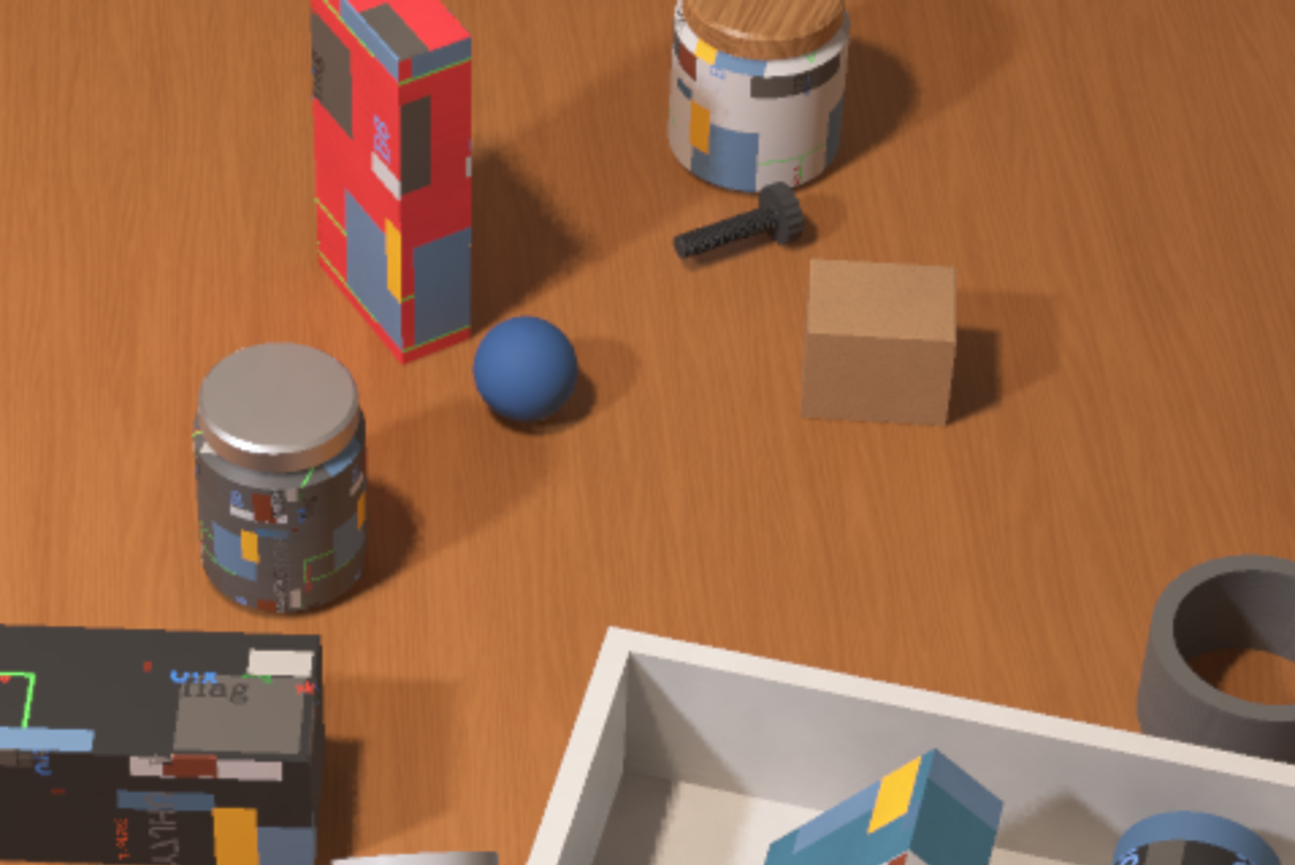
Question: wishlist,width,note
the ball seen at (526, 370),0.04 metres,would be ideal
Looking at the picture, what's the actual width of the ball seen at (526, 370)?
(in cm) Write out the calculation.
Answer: Depth ~ 174.0 cm
Opposite edges: (475, 370), (575, 370)
Apparent size = 575 - 475 = 100 px
Focal length ~ 3940 px
Real size = depth * apparent size / focal length = 174.0 * 100 / 3940 = 4.4 cm
